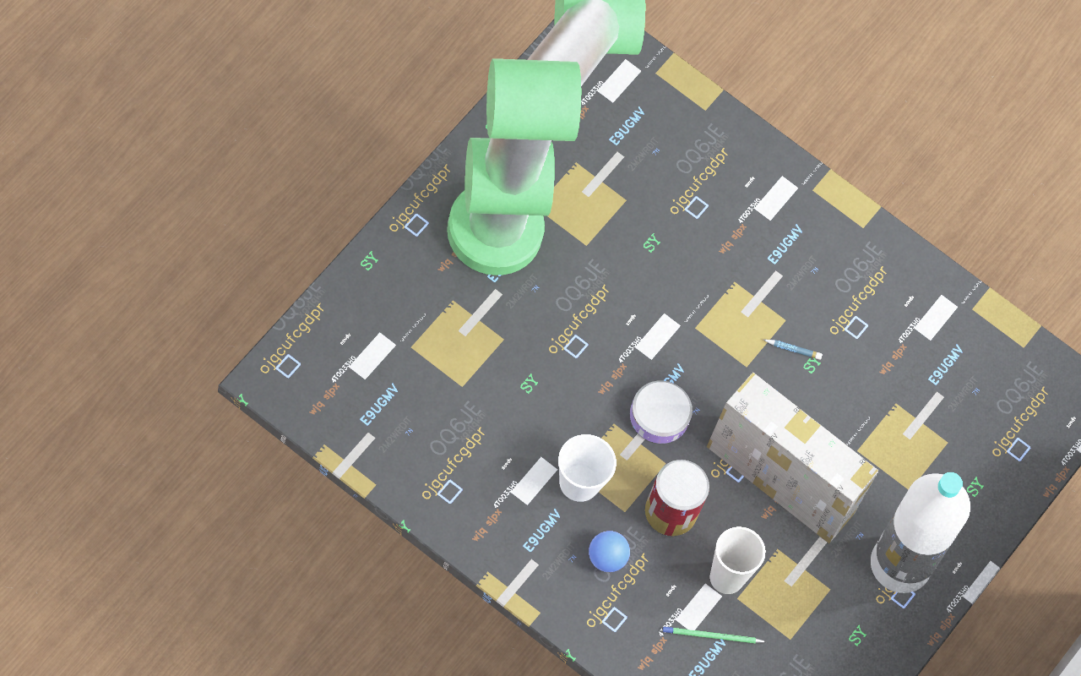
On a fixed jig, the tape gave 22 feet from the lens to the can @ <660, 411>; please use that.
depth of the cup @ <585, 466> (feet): 21.9
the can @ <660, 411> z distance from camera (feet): 22
